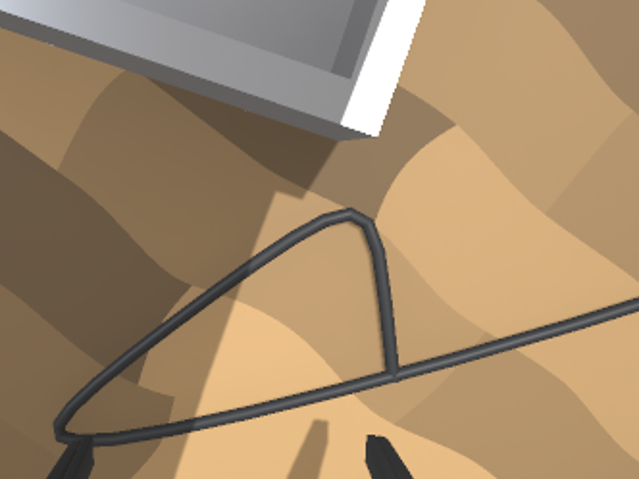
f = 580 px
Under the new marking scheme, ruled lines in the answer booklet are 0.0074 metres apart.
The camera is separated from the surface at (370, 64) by 0.104 metres.
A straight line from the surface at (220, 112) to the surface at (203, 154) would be 0.011 metres long.
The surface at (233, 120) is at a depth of 0.145 metres.
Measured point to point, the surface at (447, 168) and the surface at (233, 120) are 0.056 metres apart.
